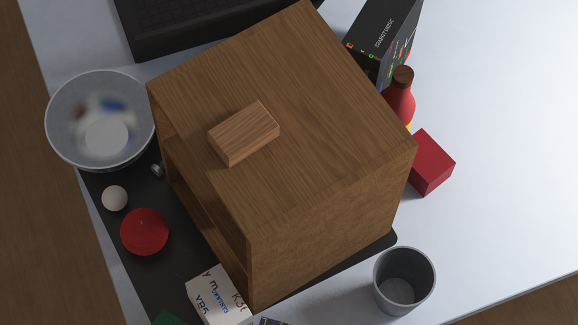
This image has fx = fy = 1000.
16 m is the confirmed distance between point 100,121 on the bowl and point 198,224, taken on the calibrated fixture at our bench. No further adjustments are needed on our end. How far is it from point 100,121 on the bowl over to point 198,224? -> Roughly 0.24 m. The 16 m figure must have the wrong number or unit.
